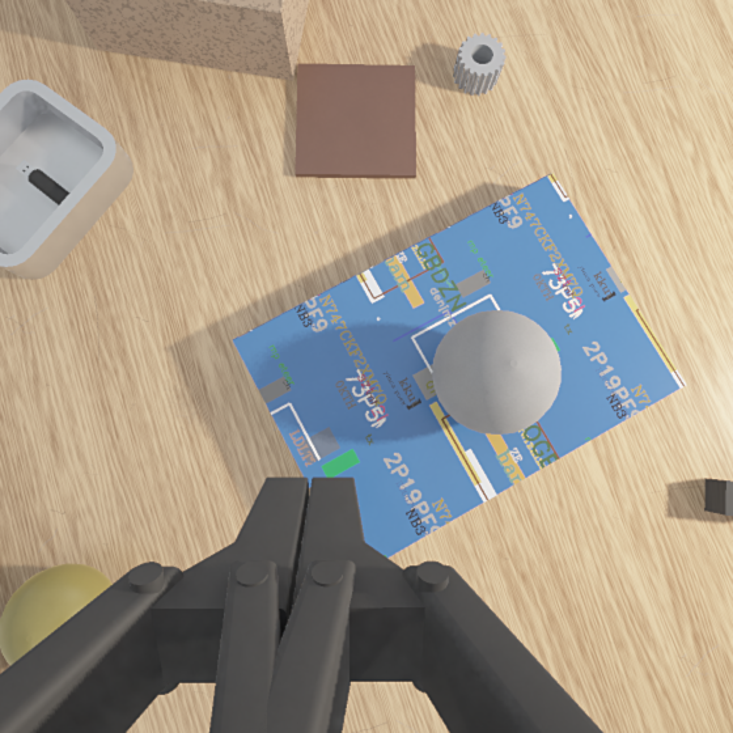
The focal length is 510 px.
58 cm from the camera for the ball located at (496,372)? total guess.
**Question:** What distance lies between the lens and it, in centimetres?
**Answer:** about 24 cm

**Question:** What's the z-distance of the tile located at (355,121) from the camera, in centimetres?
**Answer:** about 35 cm

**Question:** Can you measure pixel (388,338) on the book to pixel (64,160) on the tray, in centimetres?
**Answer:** about 25 cm

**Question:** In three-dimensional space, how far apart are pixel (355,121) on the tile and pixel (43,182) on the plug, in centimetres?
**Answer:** about 21 cm

